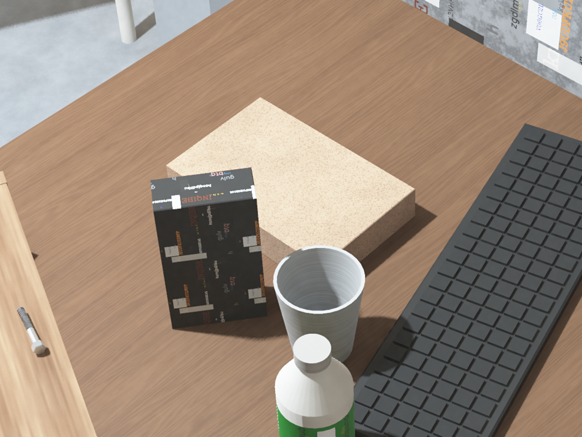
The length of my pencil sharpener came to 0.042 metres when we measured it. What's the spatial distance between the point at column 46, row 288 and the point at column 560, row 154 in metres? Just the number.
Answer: 0.534
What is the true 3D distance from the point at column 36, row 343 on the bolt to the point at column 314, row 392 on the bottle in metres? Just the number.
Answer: 0.293
